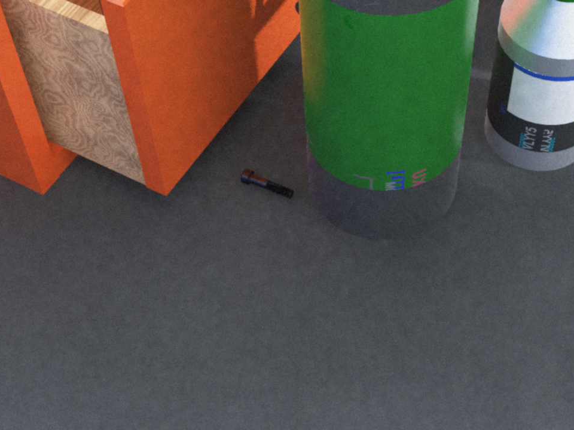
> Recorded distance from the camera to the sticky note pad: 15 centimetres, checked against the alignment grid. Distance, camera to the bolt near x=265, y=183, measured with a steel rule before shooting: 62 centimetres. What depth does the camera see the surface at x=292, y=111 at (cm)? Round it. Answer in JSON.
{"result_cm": 66}
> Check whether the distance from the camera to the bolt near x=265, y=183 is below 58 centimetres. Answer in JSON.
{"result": false}
